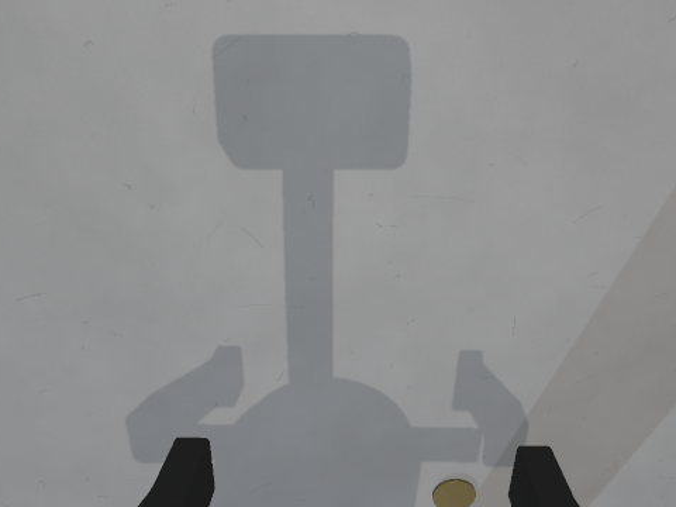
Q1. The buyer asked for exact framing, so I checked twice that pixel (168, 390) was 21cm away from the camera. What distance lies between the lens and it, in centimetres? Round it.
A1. 21

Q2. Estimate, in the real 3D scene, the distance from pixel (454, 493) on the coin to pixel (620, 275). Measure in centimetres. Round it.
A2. 13

